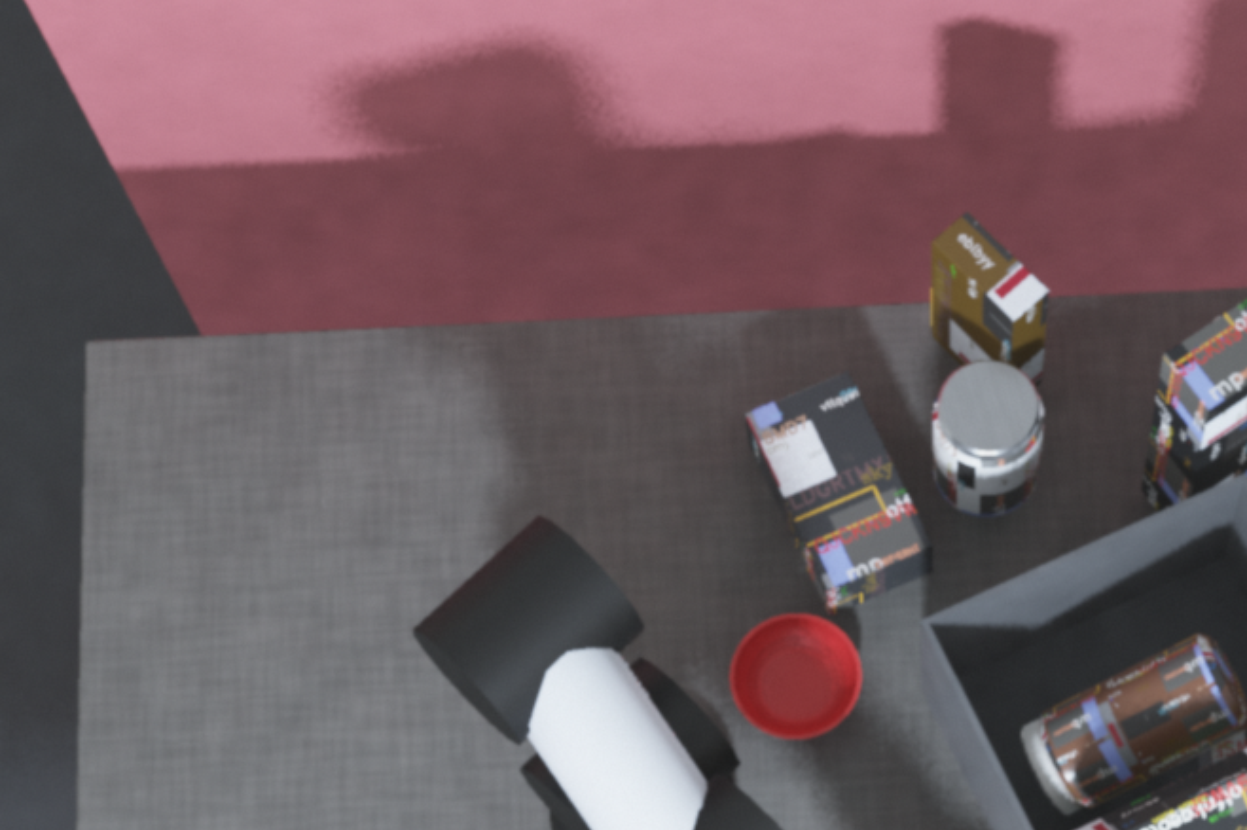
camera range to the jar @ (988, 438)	2.52 m
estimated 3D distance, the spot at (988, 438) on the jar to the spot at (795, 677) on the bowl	0.24 m
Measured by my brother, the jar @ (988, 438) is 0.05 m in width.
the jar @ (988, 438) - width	0.05 m
